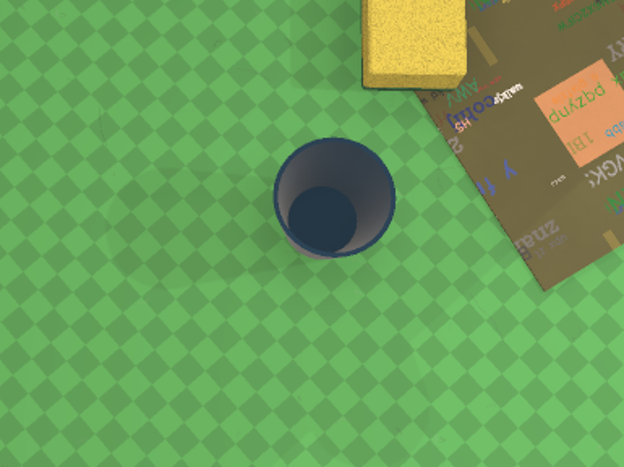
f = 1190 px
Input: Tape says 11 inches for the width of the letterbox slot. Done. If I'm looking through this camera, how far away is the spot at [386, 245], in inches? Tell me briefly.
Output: Looks like 31.7 inches.
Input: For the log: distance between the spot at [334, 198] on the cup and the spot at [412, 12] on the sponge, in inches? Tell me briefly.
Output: That's roughly 5.2 inches.
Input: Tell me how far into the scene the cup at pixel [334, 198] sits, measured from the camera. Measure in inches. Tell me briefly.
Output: Roughly 31.7 inches from the viewpoint.
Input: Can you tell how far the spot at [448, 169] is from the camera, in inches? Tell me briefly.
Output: Depth: 32.2 inches.
